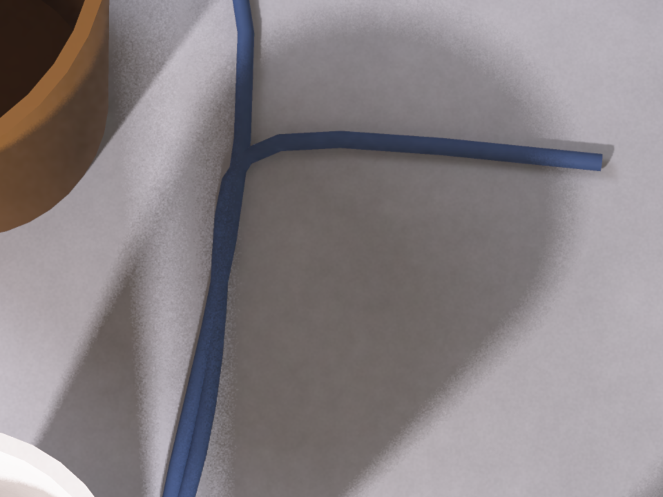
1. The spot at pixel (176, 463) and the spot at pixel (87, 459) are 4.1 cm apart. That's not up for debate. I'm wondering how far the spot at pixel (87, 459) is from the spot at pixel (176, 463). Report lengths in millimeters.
41
